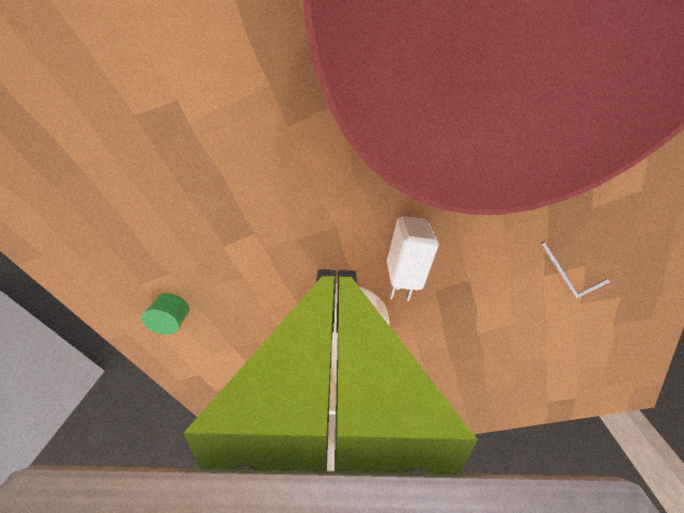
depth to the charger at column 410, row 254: 187 mm.
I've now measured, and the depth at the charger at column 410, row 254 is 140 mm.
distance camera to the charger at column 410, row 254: 140 mm.
